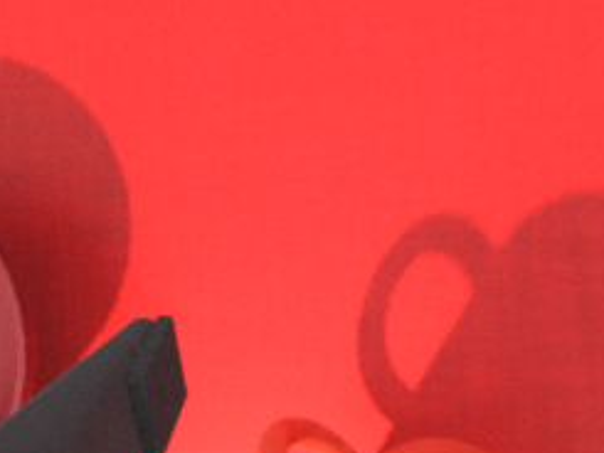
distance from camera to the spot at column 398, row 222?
Maybe 27.3 cm.
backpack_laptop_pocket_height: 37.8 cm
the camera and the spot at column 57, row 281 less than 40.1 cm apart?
yes
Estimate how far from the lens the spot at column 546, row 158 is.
25.4 cm from the camera.
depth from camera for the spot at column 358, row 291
27.9 cm from the camera.
